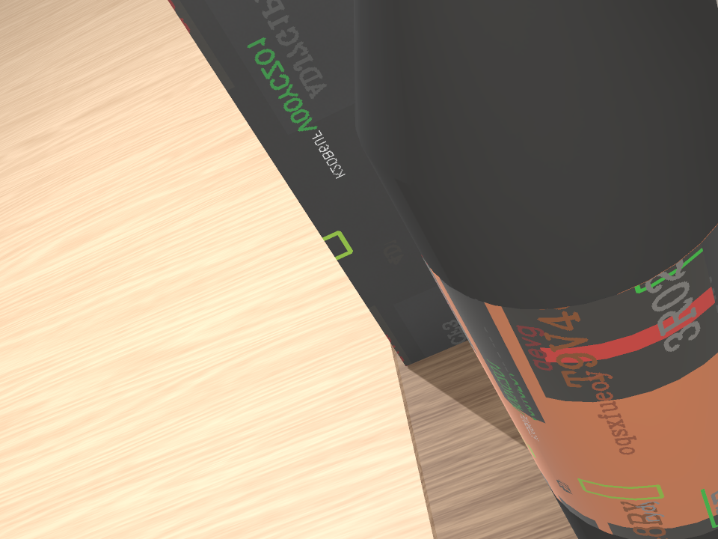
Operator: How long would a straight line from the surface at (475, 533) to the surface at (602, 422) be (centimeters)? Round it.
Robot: 13
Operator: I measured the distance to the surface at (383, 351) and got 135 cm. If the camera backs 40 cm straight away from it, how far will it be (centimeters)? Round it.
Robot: 175
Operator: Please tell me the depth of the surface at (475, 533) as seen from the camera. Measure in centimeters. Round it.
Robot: 33
